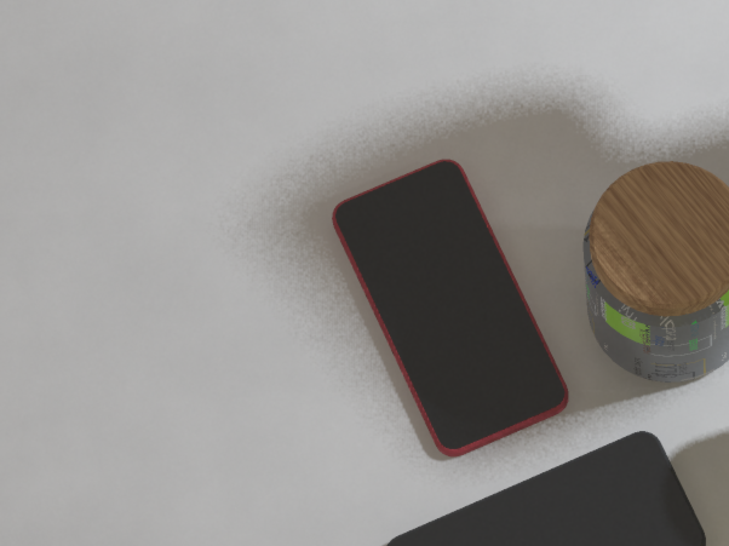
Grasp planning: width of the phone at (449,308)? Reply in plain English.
I'd put it at 8 cm.

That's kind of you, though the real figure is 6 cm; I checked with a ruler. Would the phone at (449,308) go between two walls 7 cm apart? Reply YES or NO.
YES

